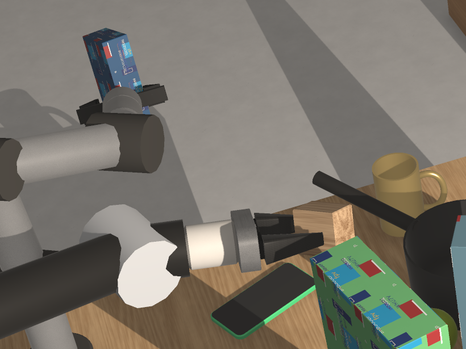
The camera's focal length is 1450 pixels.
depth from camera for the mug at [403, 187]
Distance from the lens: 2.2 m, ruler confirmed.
It's 2.2 m.
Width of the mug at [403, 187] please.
0.08 m wide.
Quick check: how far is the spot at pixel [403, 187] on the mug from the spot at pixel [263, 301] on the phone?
I get 0.27 m.
